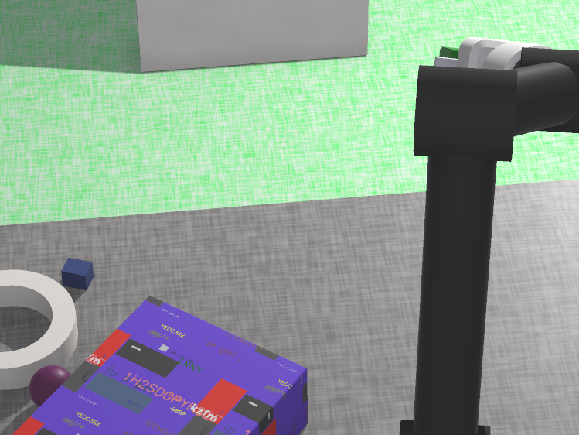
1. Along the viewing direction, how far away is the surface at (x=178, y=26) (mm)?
Maybe 2988 mm.
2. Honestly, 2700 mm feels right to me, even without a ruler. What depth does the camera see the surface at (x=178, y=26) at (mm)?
It's about 2988 mm away.
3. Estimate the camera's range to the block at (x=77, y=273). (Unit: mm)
It's roughly 1689 mm from the lens.
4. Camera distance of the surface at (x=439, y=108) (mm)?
The camera is 1192 mm from the surface at (x=439, y=108).
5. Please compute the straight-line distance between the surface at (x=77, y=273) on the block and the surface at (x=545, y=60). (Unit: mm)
Somewhere around 523 mm.
